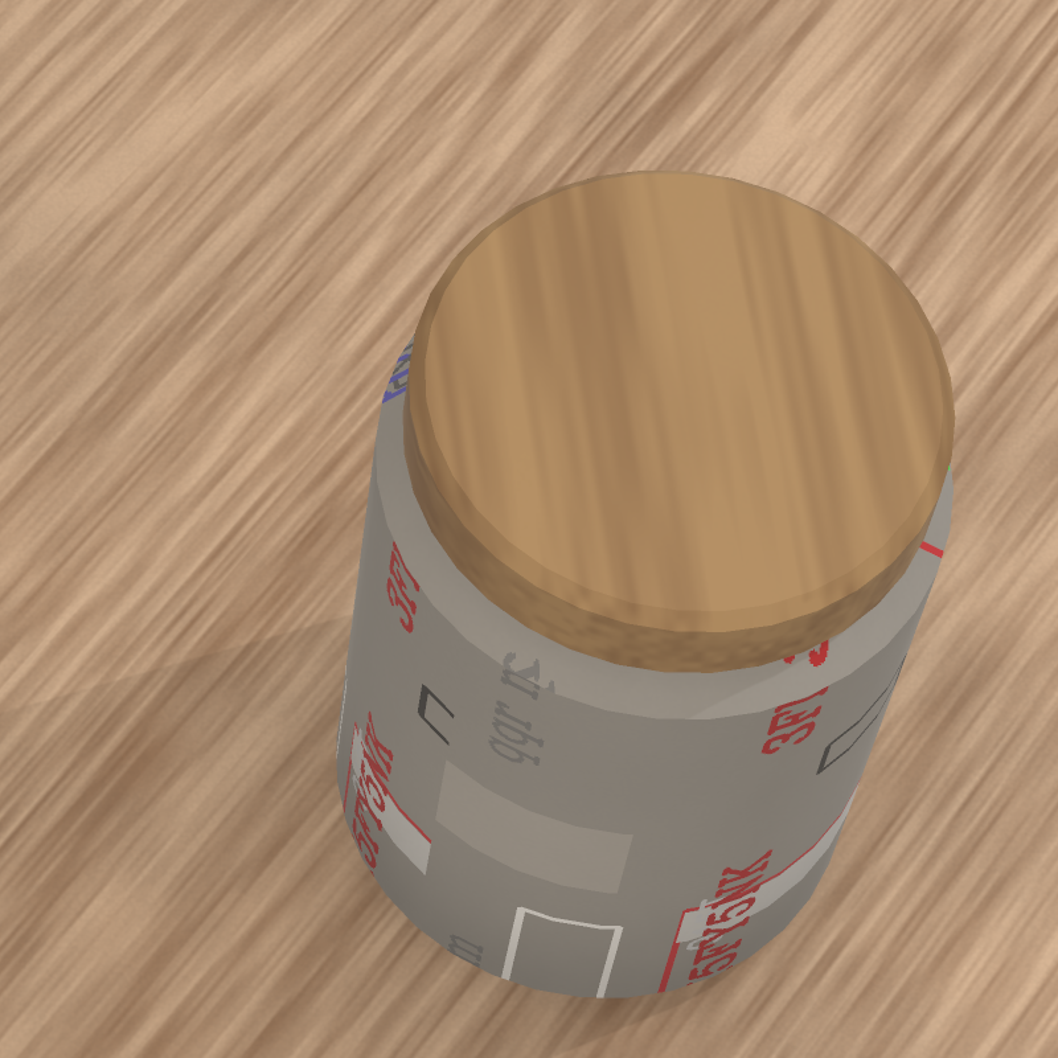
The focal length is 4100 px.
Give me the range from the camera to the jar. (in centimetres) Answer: 53.2
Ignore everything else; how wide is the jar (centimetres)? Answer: 7.8
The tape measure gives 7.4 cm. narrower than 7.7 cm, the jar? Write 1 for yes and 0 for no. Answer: 1
